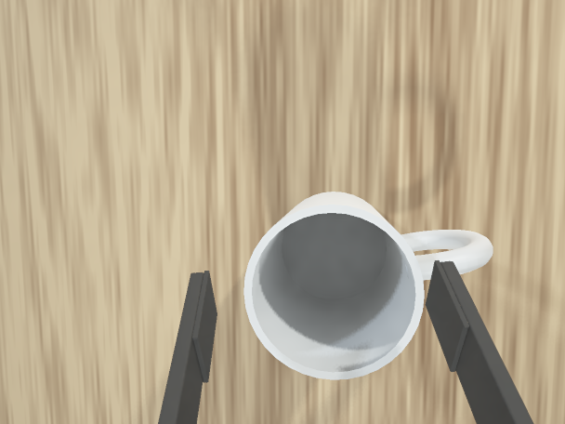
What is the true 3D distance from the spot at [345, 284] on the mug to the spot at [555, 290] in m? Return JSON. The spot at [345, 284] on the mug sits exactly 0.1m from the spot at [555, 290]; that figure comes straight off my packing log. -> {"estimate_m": 0.1}
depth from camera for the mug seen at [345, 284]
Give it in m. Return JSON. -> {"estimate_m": 0.219}
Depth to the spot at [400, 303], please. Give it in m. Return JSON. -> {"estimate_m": 0.158}
